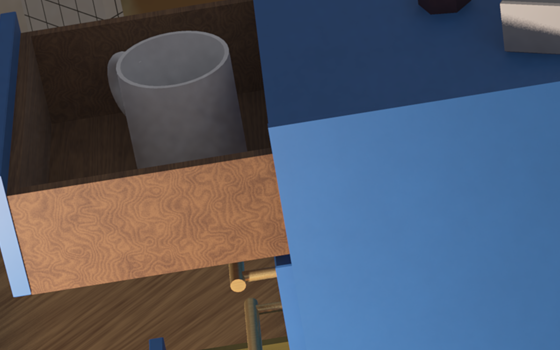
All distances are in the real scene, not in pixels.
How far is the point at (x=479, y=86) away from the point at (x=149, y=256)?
0.25 m
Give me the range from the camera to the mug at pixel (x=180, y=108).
1.42 m
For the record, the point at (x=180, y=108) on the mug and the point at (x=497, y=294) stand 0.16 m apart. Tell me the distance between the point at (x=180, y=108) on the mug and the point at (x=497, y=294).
0.16 m
